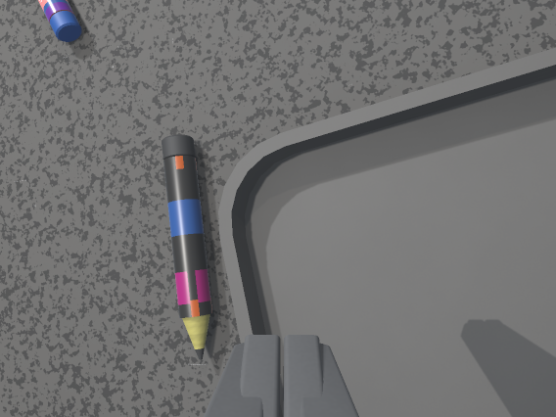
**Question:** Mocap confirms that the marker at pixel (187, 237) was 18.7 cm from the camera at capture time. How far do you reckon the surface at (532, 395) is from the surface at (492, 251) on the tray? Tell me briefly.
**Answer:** 4.8 cm

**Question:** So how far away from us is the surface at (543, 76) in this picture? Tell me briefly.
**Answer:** Depth: 15.9 cm.

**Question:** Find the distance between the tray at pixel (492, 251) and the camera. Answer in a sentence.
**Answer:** The camera is 16.3 cm from the tray at pixel (492, 251).

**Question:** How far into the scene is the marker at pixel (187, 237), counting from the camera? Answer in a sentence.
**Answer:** That's 18.7 cm.

